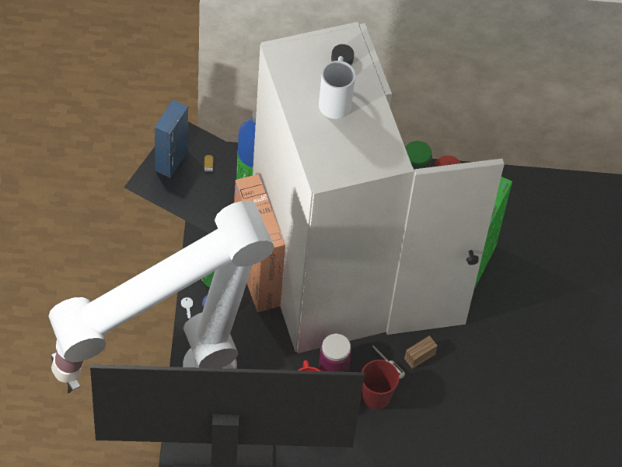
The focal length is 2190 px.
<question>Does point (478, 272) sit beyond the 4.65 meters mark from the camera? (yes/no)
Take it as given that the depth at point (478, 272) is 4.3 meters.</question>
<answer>no</answer>
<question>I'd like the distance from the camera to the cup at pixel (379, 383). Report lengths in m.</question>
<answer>4.22 meters</answer>
